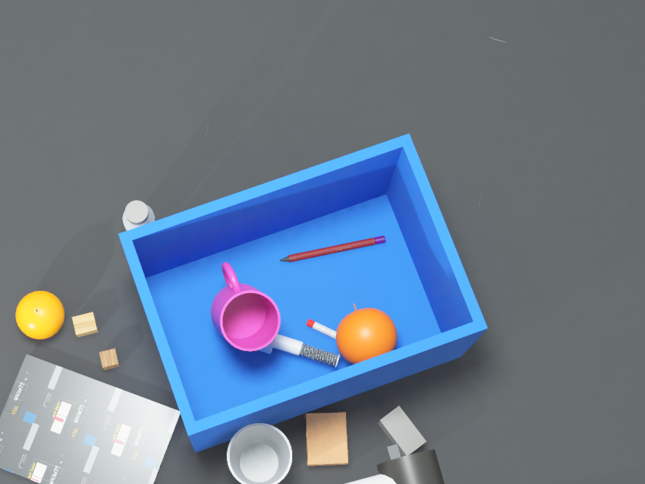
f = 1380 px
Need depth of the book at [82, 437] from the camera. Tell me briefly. Depth: 1.82 metres.
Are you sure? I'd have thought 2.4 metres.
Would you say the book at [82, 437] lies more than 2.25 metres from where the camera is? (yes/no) no
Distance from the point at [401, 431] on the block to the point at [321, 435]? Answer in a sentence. I get 0.11 metres.
